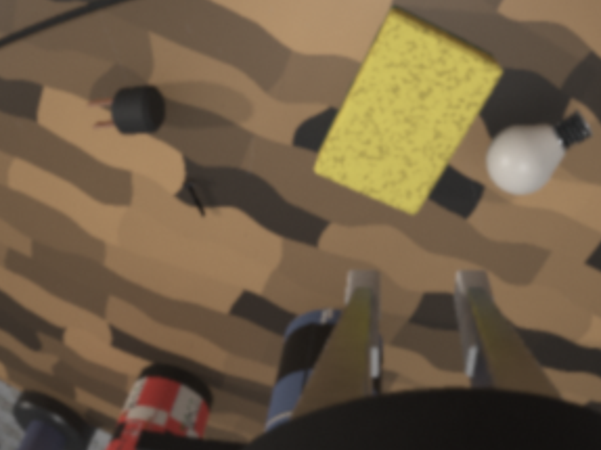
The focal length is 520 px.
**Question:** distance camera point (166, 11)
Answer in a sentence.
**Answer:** The camera is separated from point (166, 11) by 244 millimetres.

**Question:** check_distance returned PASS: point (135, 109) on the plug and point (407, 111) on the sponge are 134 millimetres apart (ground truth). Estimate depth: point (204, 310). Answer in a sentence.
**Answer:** Measured from the camera, point (204, 310) is 354 millimetres away.

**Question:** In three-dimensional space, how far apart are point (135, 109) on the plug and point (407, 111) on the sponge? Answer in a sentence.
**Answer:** The vector from point (135, 109) on the plug to point (407, 111) on the sponge has a length of 134 millimetres.

